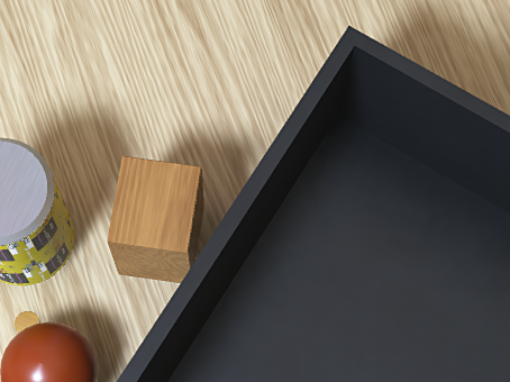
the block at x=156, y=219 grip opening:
6 cm
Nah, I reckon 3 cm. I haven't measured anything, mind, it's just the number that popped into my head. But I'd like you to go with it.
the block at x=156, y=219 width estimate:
6 cm
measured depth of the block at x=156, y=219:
78 cm
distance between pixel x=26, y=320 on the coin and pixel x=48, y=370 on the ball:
8 cm
